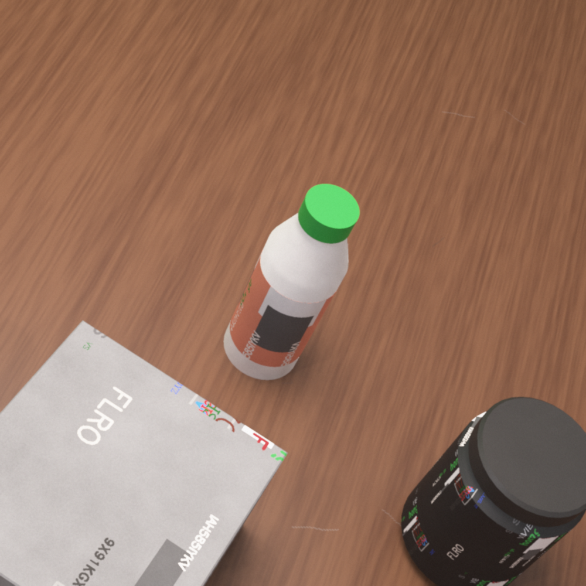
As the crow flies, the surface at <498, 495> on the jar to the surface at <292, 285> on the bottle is 0.155 m.
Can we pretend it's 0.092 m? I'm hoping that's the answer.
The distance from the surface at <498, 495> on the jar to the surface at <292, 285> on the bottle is 0.155 m.
